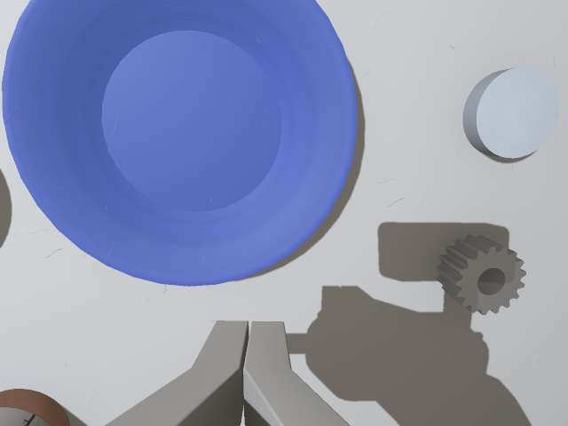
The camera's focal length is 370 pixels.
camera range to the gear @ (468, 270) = 0.206 m
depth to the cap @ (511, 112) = 0.197 m
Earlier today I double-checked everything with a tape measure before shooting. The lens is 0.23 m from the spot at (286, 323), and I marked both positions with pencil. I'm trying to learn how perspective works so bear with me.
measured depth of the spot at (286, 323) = 0.23 m
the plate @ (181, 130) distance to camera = 0.193 m
